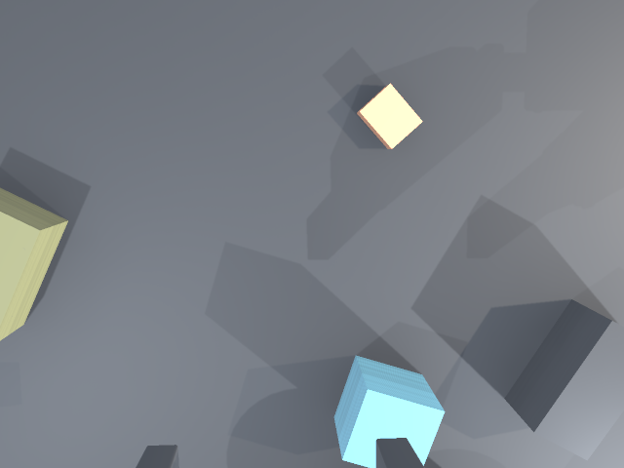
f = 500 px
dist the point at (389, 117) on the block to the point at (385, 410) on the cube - 13.2 cm
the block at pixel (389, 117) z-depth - 22.9 cm
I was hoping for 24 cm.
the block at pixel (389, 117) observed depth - 22.9 cm
